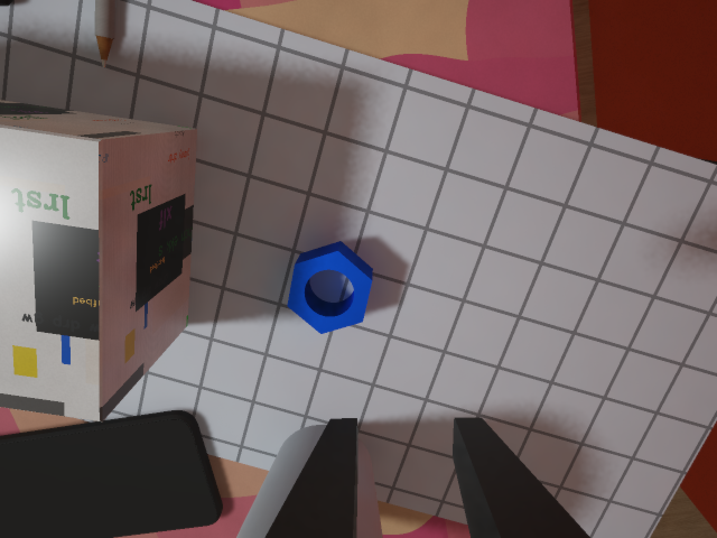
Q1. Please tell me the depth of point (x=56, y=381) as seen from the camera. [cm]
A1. 19.6 centimeters

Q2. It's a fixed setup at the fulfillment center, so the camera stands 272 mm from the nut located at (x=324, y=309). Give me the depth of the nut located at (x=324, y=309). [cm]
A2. 27.2 centimeters

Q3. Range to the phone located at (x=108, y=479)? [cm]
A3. 31.2 centimeters

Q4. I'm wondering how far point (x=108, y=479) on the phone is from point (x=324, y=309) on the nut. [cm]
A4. 17 centimeters

